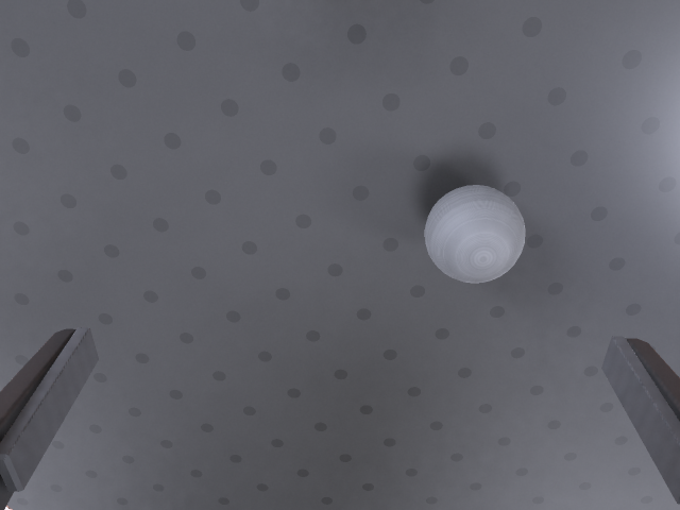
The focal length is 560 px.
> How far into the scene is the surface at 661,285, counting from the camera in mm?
Looks like 280mm.
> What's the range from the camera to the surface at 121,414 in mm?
About 337mm.
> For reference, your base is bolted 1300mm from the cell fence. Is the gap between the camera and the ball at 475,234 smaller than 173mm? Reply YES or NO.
NO
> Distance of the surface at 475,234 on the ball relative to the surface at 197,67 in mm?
Around 134mm.
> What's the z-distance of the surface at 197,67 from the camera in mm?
Somewhere near 233mm.
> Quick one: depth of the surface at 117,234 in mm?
About 274mm from the camera.
